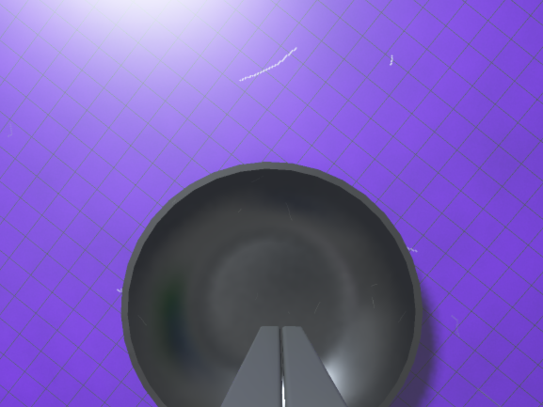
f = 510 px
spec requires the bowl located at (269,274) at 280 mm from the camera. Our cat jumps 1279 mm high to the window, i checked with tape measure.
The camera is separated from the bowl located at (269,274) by 239 mm.
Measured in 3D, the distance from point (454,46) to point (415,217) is 81 mm.
